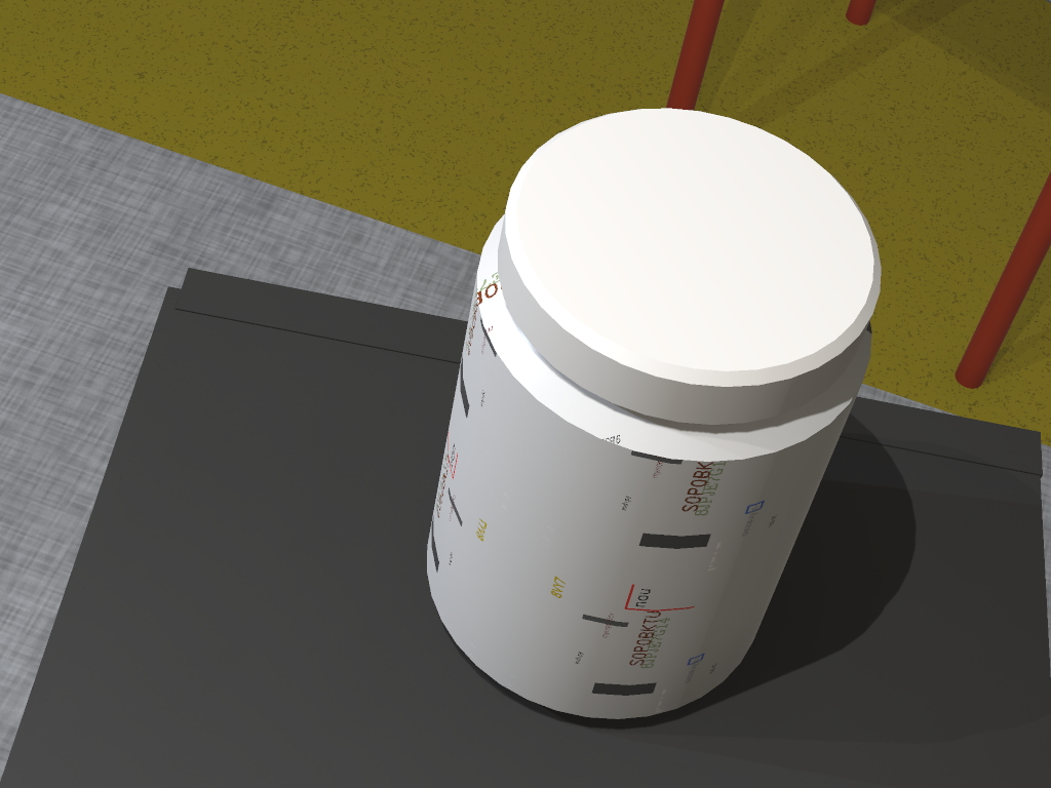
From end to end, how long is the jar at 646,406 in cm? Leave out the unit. 13.5
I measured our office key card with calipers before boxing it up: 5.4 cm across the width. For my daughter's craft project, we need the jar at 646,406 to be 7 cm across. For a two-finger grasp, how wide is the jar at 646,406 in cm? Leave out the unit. 7.7
